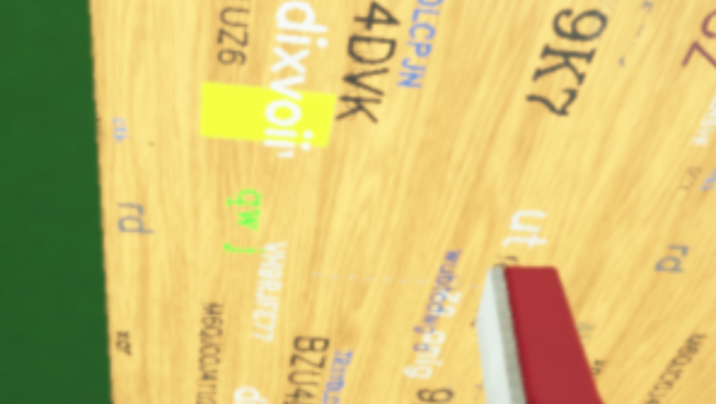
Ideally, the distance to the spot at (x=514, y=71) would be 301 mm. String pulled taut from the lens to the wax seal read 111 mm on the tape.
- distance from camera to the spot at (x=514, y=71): 396 mm.
